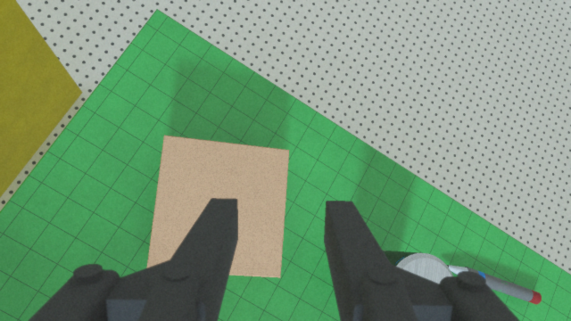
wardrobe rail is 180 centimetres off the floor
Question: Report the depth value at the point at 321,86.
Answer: 144.1 centimetres.

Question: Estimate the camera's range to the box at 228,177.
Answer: 40.1 centimetres.

